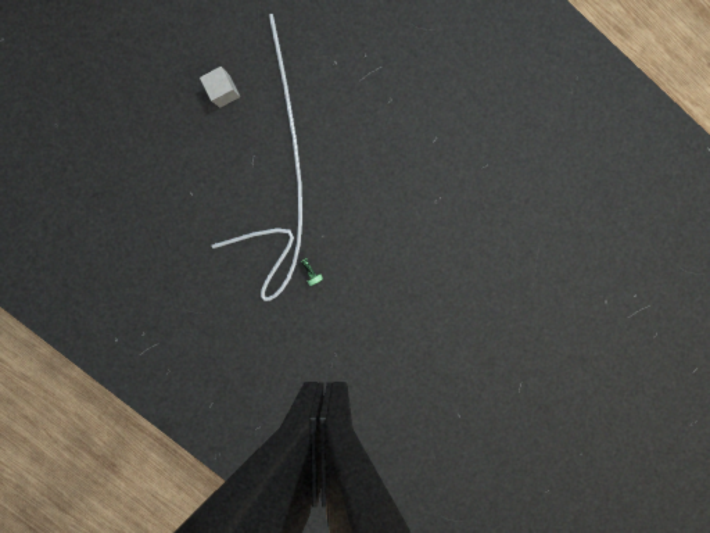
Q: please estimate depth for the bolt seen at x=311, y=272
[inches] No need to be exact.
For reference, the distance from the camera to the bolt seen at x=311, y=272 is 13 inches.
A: 13 inches
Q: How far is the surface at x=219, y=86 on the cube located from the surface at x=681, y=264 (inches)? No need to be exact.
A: 16 inches
